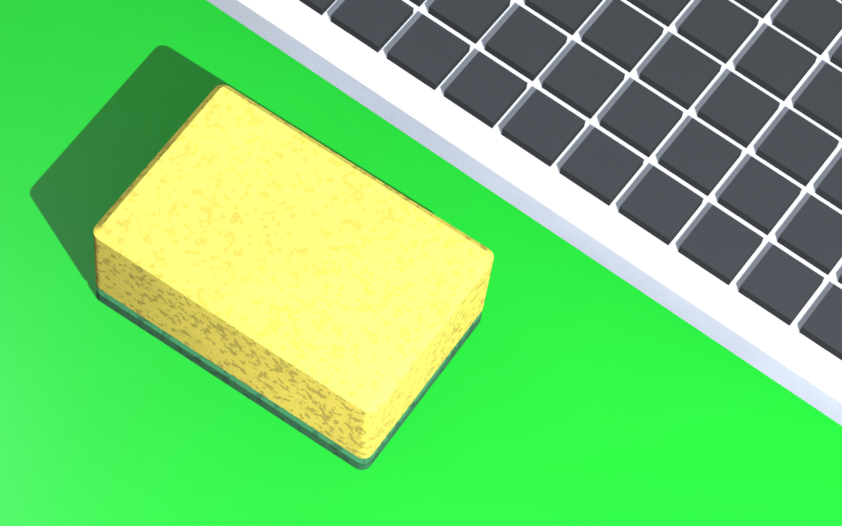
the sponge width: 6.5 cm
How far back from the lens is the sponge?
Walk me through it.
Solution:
Physical size ≈ 6.5 cm (your figure)
Endpoints: (219, 378), (357, 166)
Size in the image = sqrt((357 - 219)^2 + (378 - 166)^2) = 253 px
Focal length ≈ 2730 px
Distance from the camera = focal length * physical size / size in the image = 2730 * 6.5 / 253 = 70.1 cm
